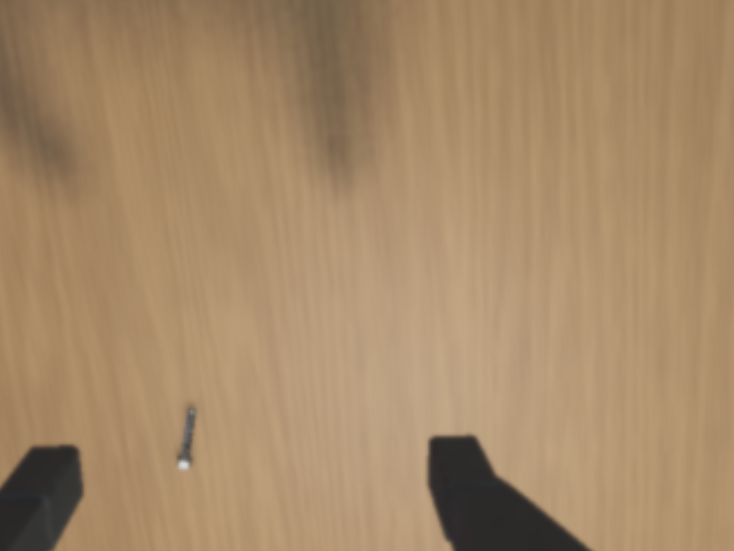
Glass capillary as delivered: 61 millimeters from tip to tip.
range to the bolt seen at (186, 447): 228 millimeters
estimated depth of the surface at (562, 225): 224 millimeters
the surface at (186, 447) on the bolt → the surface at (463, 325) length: 95 millimeters
